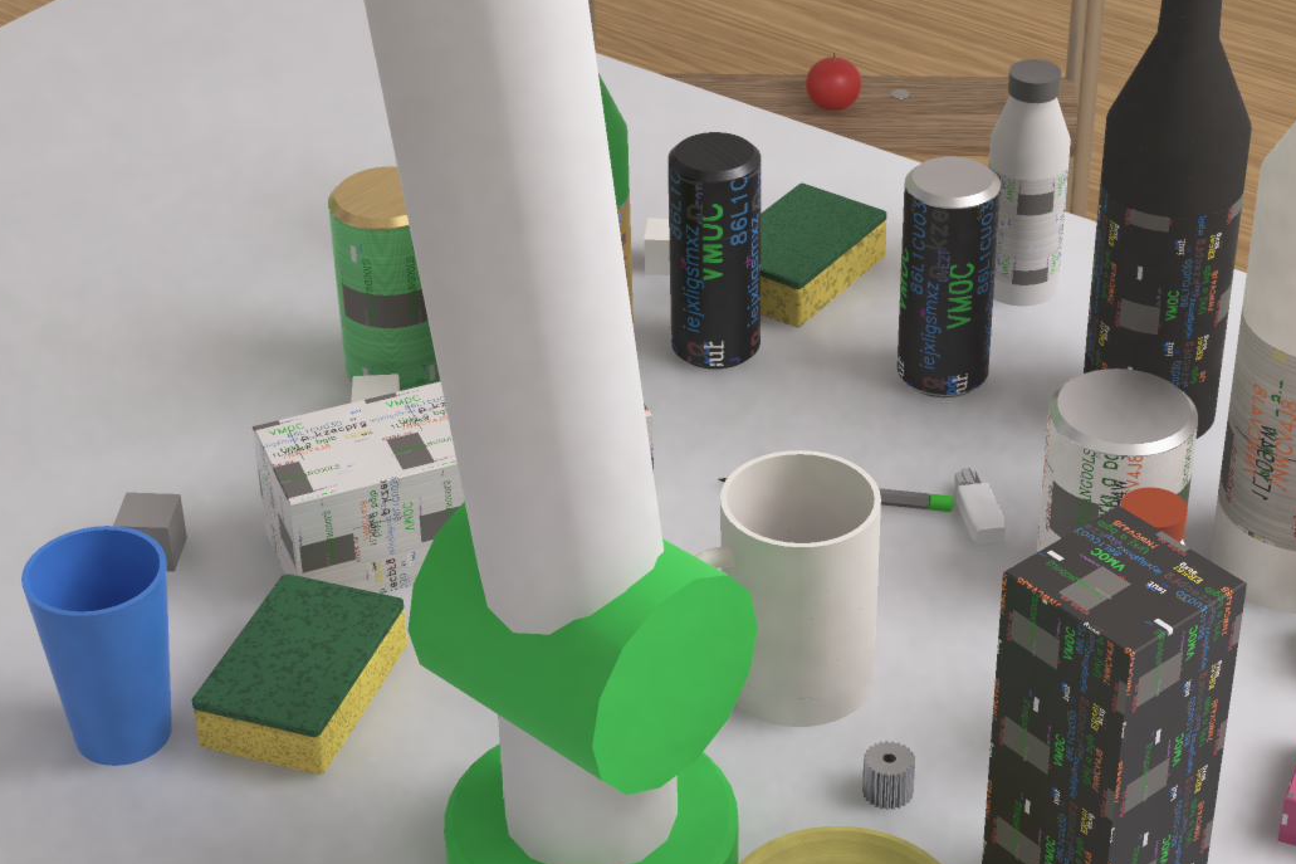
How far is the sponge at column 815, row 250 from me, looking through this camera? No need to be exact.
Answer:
160 cm
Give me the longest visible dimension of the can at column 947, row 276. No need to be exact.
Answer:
14 cm
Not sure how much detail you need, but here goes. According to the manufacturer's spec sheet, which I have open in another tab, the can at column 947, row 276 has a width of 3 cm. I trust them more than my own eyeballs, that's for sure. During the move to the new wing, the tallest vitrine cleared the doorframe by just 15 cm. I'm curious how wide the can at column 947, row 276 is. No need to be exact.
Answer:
3 cm
